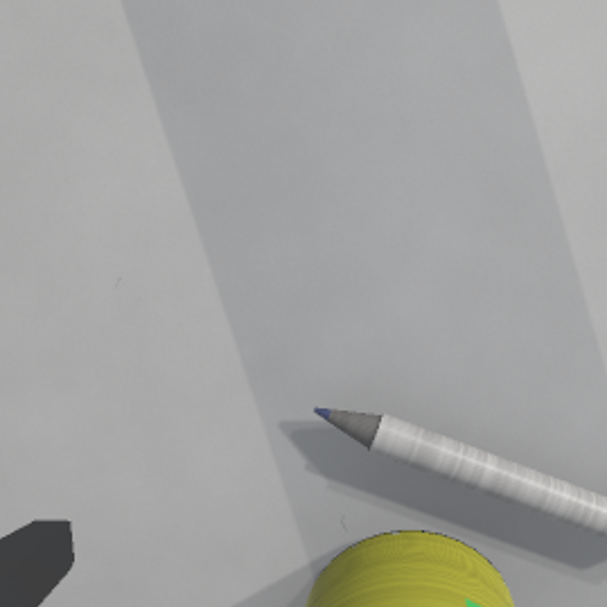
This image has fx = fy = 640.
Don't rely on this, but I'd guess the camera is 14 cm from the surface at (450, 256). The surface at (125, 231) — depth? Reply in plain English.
About 18.8 cm from the camera.
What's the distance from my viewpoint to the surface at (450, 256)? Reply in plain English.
17.4 cm or so.
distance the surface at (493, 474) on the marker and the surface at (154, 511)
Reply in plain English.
Straight line: 10.3 cm.
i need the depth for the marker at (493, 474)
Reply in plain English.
Roughly 17.1 cm.
